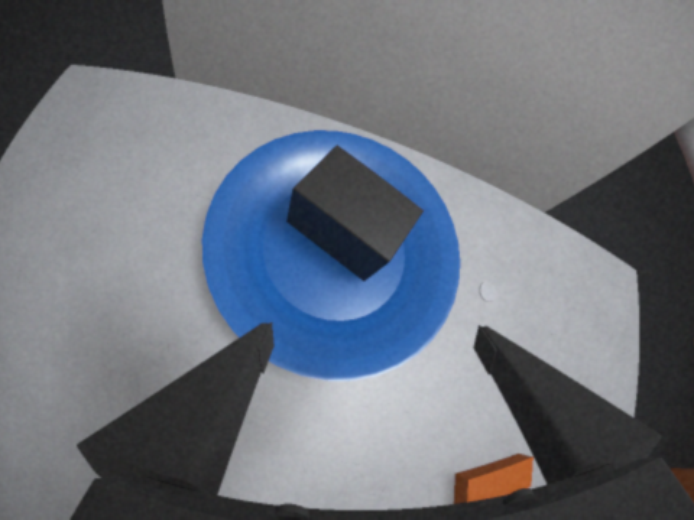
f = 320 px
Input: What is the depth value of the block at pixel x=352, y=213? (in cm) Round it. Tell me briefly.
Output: Depth: 18 cm.
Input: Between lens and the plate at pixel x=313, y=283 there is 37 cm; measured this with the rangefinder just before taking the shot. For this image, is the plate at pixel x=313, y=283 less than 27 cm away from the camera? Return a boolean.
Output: false
